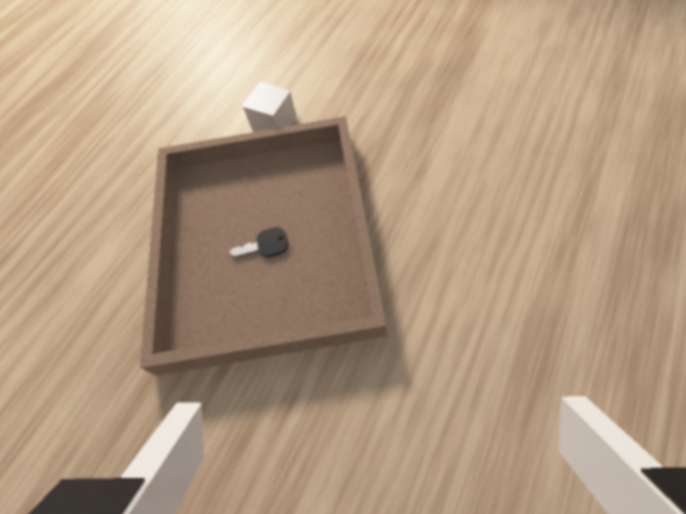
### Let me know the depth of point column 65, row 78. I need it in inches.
About 18 in.

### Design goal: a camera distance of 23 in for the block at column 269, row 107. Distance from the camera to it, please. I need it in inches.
About 15 in from the camera.

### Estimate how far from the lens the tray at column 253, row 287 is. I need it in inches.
Approximately 13 in.

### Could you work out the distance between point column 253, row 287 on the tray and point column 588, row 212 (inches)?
Roughly 10 in in a straight line.

